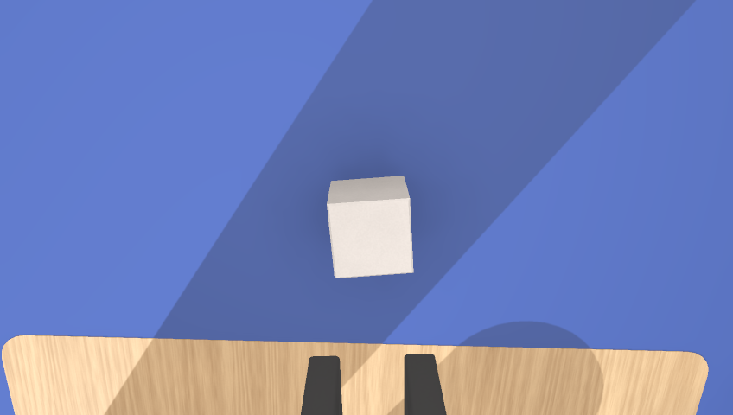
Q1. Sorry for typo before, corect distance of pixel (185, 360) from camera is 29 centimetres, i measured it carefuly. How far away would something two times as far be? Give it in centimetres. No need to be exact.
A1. 58

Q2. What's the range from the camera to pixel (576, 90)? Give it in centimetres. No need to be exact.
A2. 24

